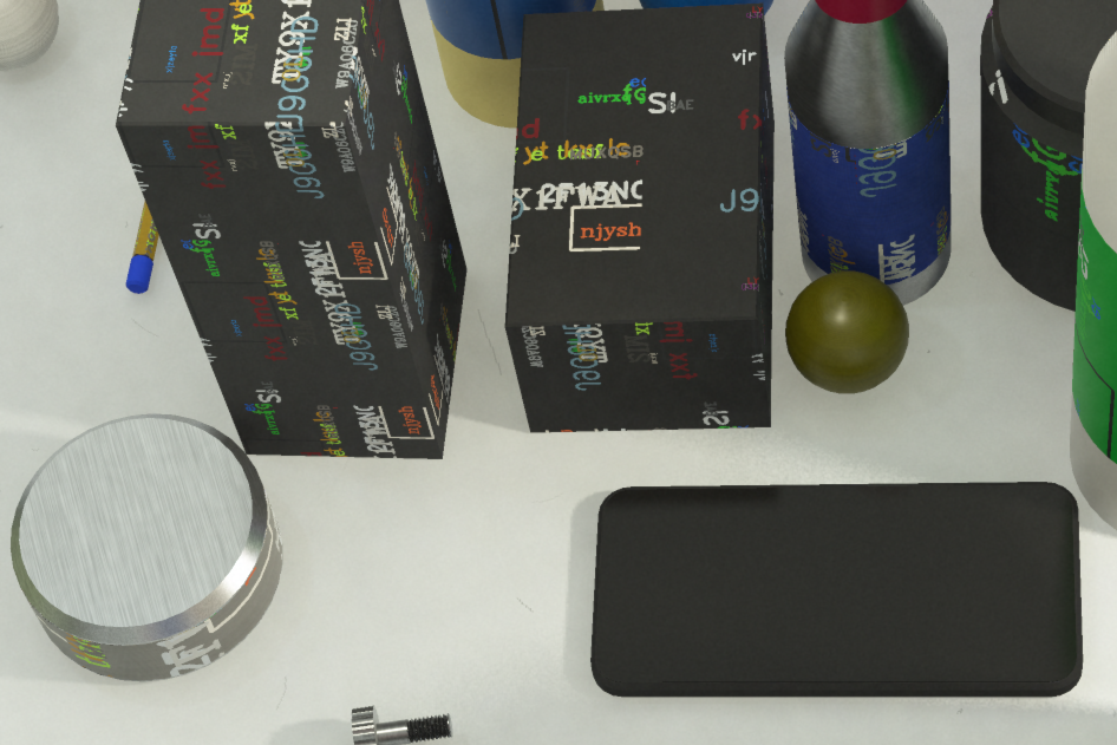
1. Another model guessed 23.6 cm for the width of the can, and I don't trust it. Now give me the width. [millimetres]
About 84 millimeters across.
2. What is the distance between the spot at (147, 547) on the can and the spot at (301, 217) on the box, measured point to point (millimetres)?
Roughly 136 millimeters.
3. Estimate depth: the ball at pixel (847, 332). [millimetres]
About 1009 millimeters.
